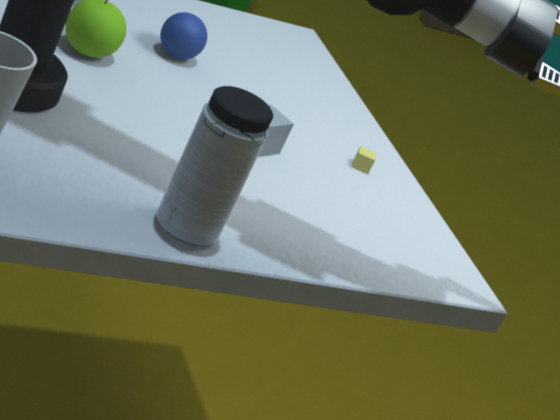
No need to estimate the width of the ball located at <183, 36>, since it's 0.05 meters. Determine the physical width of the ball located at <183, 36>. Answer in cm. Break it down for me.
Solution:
Physical size ≈ 5.0 cm, as given
There's nothing to calculate: the width is 5.0 cm.
